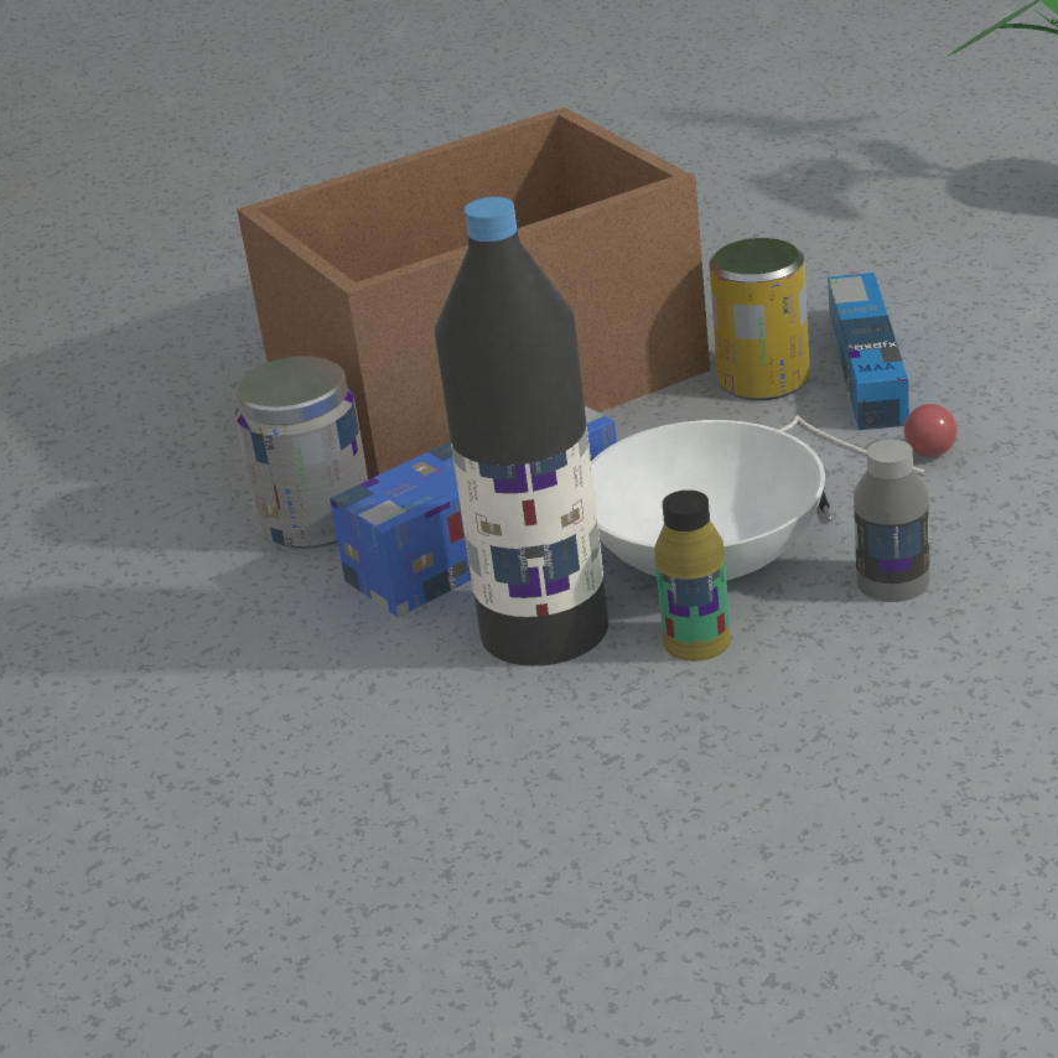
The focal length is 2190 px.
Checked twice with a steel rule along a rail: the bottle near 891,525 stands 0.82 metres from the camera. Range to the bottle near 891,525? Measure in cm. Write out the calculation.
Distance from the camera ≈ 82.0 cm (from the question)
No estimate is needed, so the answer is 82.0 cm.
